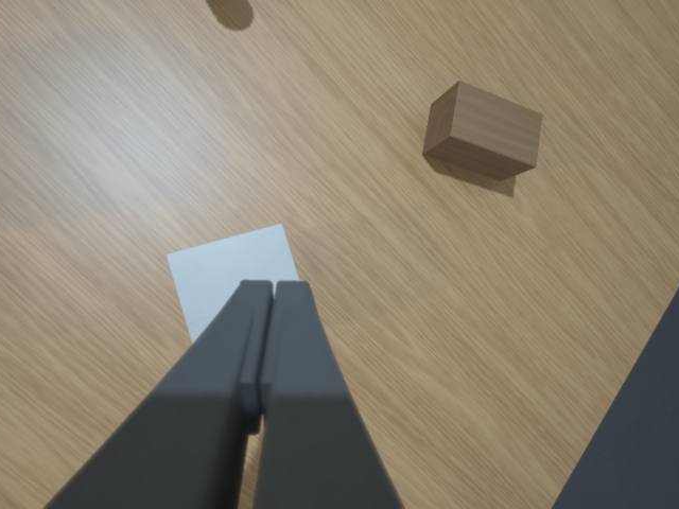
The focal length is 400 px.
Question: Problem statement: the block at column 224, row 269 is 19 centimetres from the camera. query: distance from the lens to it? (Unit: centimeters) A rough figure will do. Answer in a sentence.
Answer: The answer is 19 centimetres.

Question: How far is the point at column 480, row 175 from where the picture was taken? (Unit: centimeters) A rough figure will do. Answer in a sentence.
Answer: The camera is 32 centimetres from the point at column 480, row 175.

